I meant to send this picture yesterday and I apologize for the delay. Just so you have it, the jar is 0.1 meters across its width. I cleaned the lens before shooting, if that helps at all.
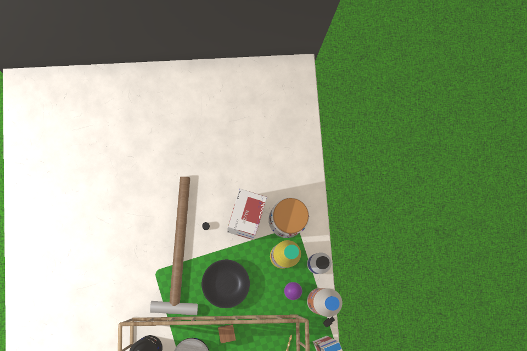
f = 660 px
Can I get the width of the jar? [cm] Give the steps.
Actual span = 10.0 cm (given)
There's nothing to calculate: the width is 10.0 cm.
